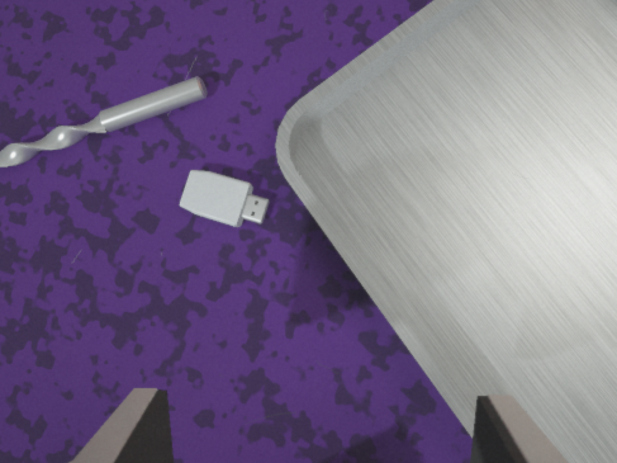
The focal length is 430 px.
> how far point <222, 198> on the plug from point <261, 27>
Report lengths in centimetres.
6.2
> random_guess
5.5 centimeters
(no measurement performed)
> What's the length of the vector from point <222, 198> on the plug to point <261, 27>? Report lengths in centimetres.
6.2
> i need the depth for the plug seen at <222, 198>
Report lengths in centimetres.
13.6
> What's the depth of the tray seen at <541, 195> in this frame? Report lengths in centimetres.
12.6
